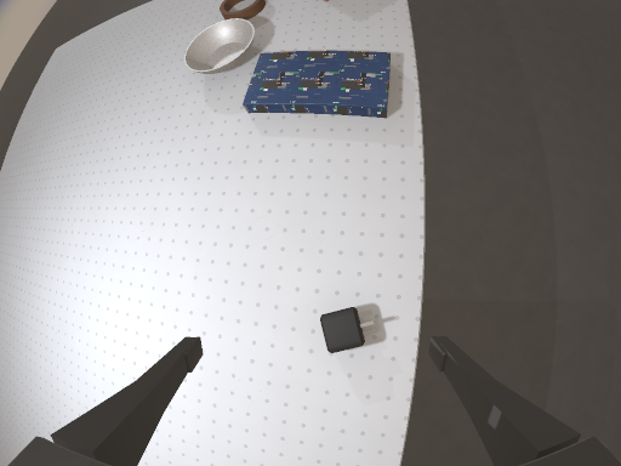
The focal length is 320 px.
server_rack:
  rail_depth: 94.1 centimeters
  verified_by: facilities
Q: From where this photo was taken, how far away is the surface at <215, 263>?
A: About 41.3 centimeters
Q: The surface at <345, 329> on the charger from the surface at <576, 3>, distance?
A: About 232.4 centimeters
